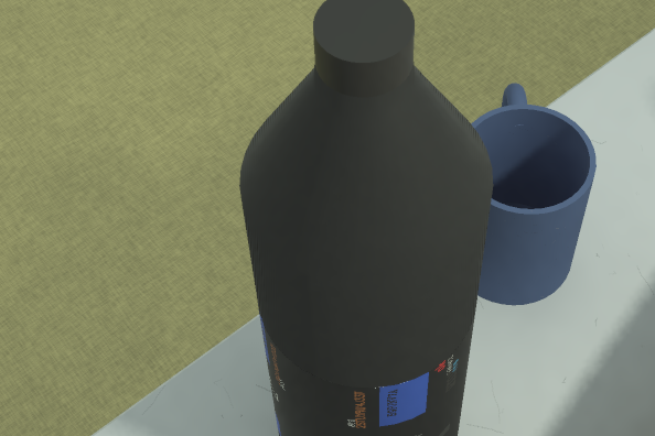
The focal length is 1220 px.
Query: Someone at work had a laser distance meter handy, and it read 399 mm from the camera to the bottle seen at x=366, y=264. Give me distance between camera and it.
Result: 399 mm
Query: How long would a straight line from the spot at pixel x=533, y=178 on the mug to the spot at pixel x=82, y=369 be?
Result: About 772 mm
